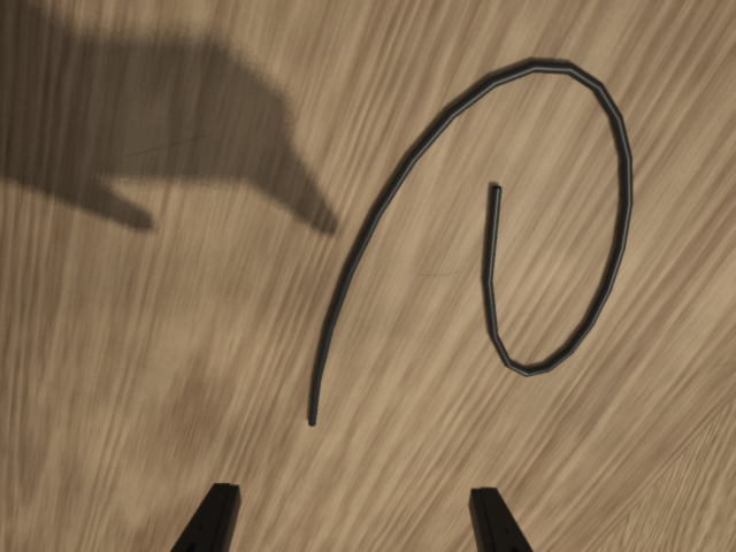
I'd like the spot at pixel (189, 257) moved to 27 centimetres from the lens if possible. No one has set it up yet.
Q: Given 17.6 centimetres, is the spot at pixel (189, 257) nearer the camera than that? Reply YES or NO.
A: NO
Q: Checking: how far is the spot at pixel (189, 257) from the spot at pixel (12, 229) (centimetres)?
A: 6.8
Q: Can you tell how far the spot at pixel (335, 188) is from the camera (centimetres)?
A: 19.5
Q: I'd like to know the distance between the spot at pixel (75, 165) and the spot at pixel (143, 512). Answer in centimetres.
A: 18.6
